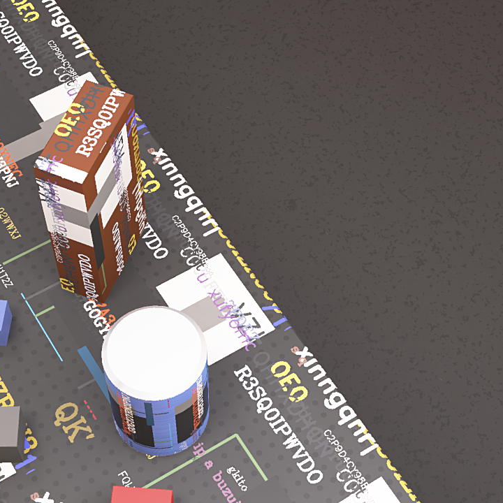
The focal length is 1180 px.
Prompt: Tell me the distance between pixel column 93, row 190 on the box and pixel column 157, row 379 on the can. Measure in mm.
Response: approximately 146 mm

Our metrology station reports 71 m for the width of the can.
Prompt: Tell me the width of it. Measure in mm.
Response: Roughly 71 mm. The 71 m figure must have the wrong number or unit.

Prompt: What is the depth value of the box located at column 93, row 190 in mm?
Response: approximately 846 mm

